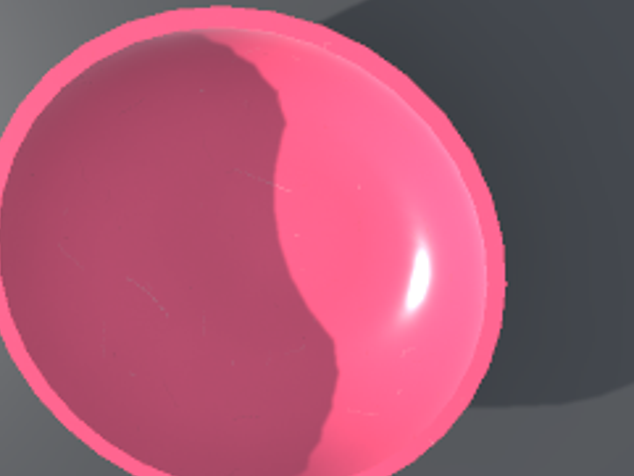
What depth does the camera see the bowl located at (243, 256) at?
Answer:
About 0.16 meters
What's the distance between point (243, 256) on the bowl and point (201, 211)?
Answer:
About 0.01 meters
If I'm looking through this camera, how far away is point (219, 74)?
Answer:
About 0.14 meters
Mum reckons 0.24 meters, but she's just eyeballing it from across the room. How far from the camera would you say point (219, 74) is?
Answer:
About 0.14 meters
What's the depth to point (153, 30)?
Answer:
About 0.13 meters
